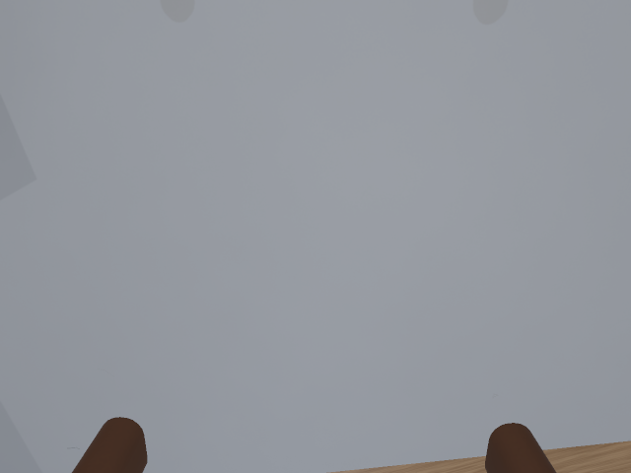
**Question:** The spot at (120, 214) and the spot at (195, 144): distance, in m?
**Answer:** 0.042 m

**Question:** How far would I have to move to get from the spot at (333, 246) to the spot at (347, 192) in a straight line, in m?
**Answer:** 0.023 m

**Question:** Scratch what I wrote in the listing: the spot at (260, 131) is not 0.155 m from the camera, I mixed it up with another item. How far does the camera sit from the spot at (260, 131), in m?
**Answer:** 0.156 m

